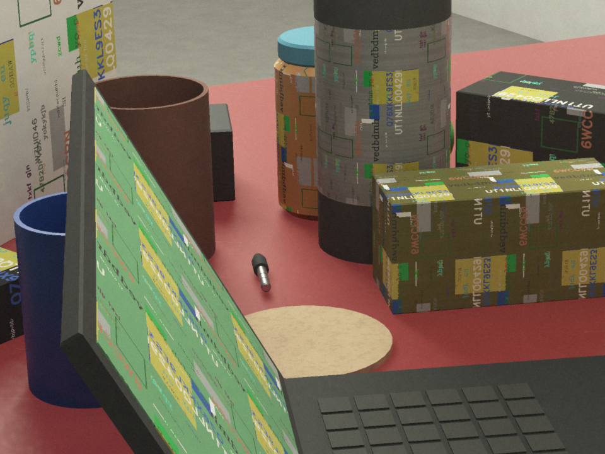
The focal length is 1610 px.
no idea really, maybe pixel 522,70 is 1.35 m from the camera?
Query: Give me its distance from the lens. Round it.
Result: About 1.49 m
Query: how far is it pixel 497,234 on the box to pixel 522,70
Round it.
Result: About 0.56 m
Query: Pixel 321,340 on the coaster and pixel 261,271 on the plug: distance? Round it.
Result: About 0.11 m
